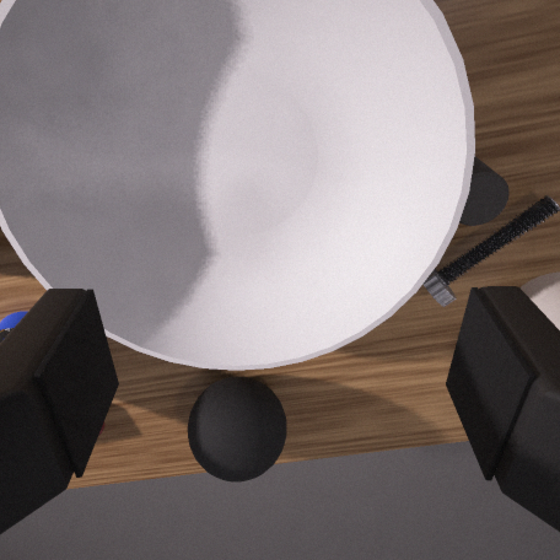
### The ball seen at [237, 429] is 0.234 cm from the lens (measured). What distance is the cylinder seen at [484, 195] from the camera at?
about 0.188 m

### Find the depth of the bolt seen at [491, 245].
about 0.216 m

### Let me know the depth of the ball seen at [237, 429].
0.234 cm can't be right. It looks like about 0.234 m.

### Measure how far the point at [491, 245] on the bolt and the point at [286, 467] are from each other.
about 1.433 m

